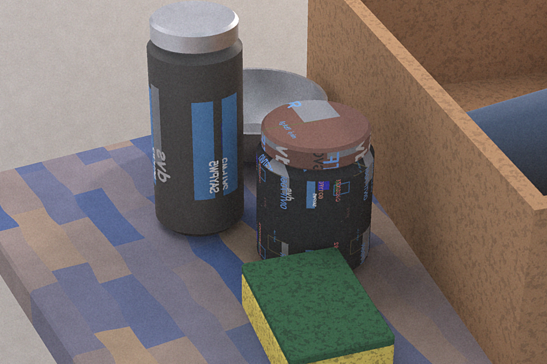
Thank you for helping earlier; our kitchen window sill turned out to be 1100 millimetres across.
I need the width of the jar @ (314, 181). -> 73 millimetres
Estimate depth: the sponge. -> 665 millimetres
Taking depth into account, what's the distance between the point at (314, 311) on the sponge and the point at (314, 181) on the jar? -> 82 millimetres
